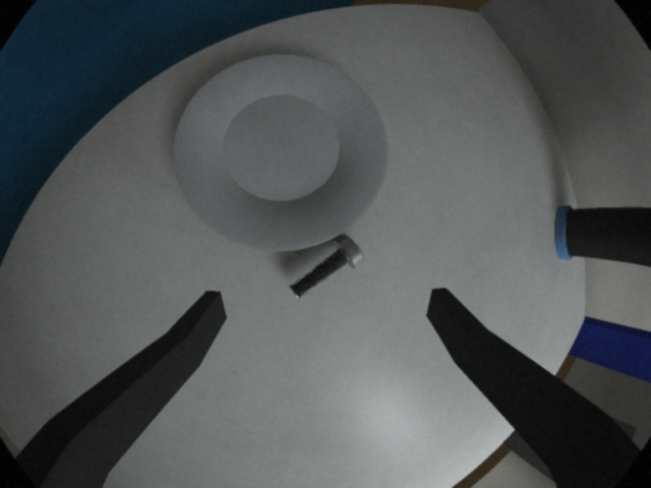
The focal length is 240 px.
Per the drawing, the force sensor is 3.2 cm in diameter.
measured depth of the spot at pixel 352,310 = 16.9 cm.
